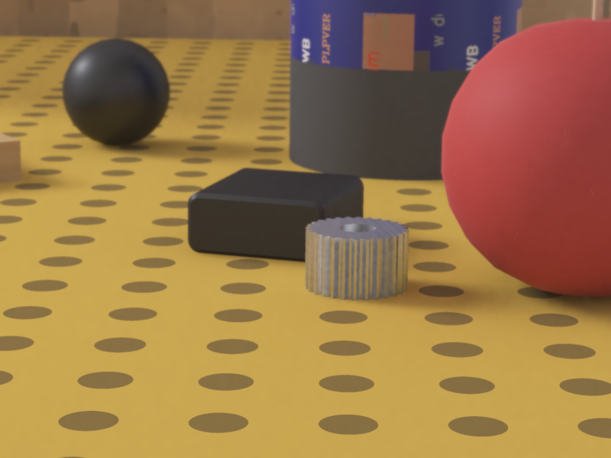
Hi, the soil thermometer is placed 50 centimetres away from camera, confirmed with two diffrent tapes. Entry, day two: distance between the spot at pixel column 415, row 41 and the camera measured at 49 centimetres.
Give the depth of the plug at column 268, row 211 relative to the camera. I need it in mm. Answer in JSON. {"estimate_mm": 396}
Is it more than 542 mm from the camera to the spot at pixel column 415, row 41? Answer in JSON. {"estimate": false}
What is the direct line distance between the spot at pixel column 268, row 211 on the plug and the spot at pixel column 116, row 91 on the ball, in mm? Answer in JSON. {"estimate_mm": 151}
